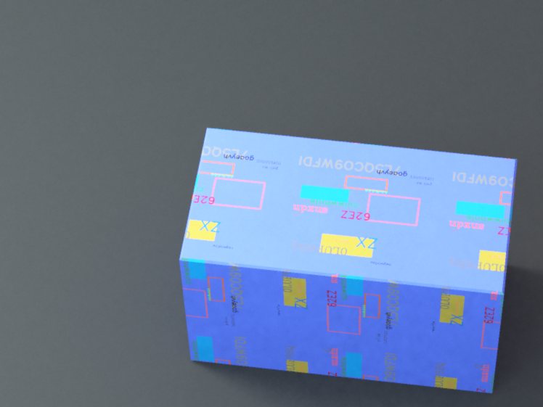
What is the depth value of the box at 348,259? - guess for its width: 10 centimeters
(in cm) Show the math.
Physical span ~ 12.0 cm
Opposite edges: (183, 243), (505, 276)
Apparent span = sqrt((505 - 183)**2 + (276 - 243)**2) = 324 px
Focal length ~ 2050 px
Distance = focal length * physical span / apparent span = 2050 * 12.0 / 324 = 75.9 cm
